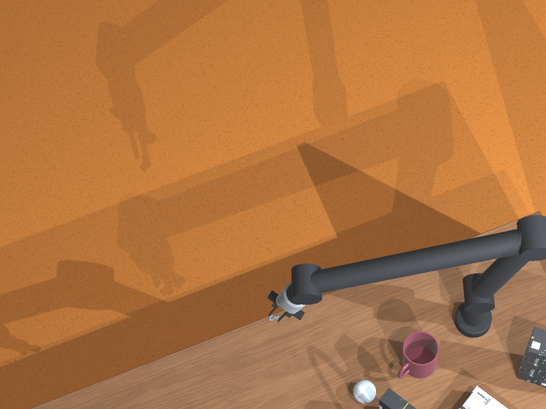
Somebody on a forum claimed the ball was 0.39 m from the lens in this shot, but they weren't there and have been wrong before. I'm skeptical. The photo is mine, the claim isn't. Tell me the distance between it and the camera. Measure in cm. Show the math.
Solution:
Real size ≈ 5.5 cm
Edges: (353, 391), (375, 391)
Apparent size = 375 - 353 = 22 px
Focal length ≈ 1050 px
Distance from the camera = focal length × real size / apparent size = 1050 × 5.5 / 22 = 262.5 cm
